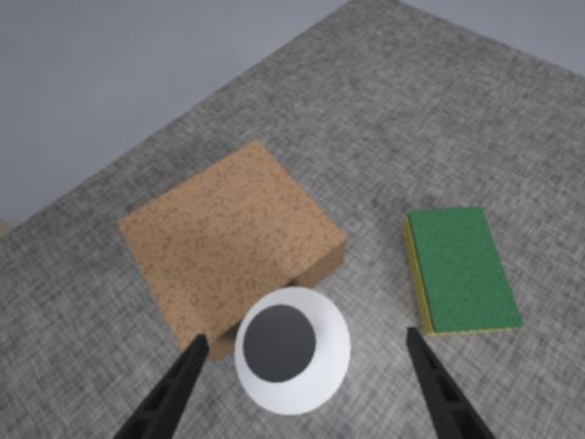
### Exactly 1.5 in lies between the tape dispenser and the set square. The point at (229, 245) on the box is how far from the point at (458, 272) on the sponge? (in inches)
7.8

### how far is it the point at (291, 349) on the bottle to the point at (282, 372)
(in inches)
0.4

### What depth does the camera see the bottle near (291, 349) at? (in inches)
4.5

